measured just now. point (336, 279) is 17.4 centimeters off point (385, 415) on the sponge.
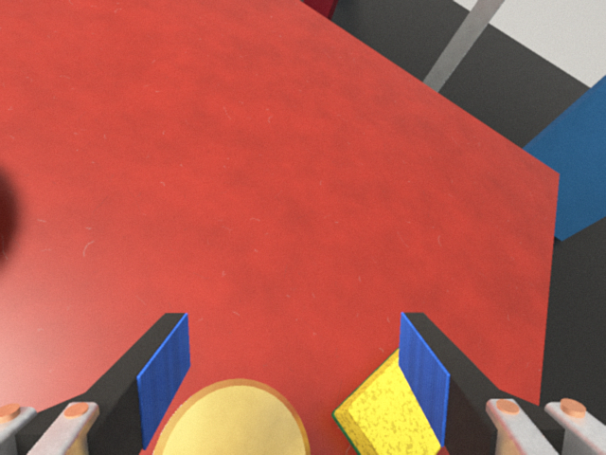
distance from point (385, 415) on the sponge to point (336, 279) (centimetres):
17.4
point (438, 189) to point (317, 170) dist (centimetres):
24.5
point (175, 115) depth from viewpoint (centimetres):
53.2
